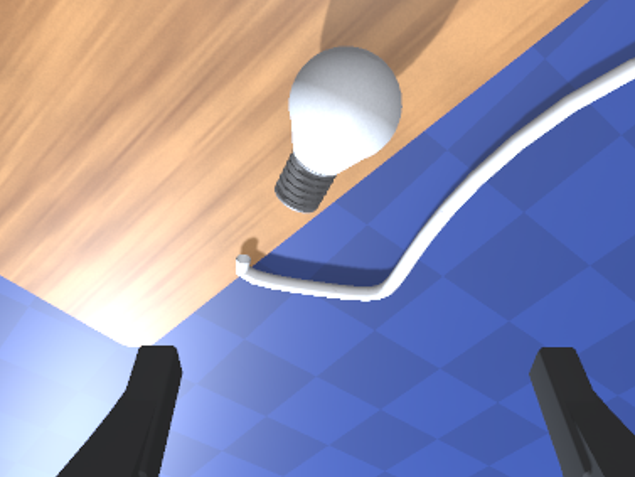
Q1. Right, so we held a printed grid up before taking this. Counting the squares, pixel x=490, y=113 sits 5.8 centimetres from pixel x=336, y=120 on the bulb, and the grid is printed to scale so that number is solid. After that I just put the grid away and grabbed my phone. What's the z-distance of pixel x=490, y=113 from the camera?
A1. Around 16.7 centimetres

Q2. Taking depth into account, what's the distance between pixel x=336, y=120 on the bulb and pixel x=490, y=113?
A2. 5.8 centimetres

